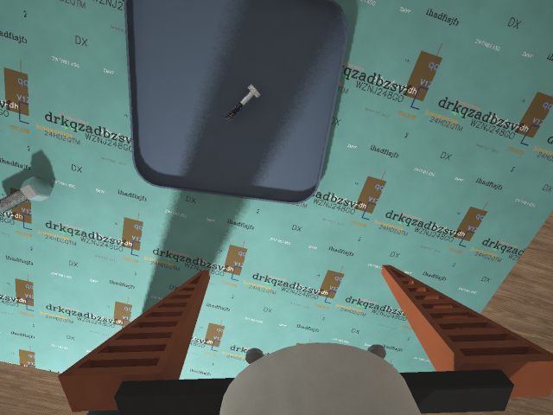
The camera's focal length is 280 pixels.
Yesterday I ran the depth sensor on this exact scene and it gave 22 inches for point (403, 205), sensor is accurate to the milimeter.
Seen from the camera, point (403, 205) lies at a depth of 22 inches.
